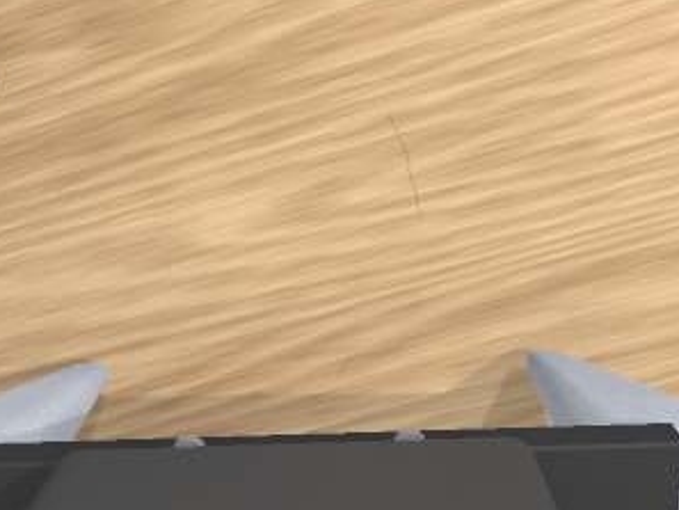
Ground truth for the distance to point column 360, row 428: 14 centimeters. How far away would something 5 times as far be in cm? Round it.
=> 70 centimeters
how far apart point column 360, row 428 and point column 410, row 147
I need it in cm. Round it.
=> 6 centimeters
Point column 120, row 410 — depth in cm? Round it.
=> 14 centimeters
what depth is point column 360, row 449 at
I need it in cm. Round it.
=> 8 centimeters
